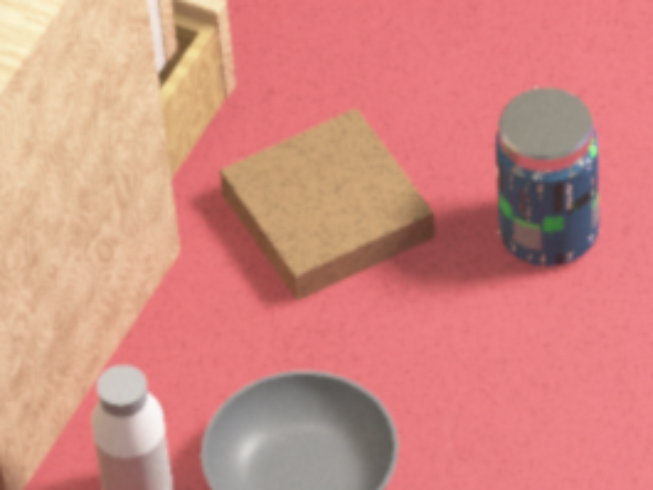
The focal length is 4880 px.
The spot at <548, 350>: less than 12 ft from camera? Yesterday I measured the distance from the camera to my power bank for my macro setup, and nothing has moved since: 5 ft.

Yep.

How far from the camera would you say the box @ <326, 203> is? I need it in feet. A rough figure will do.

About 10 ft.

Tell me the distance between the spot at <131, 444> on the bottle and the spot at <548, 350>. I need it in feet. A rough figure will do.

About 1 ft.

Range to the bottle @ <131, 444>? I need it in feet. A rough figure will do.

About 10 ft.

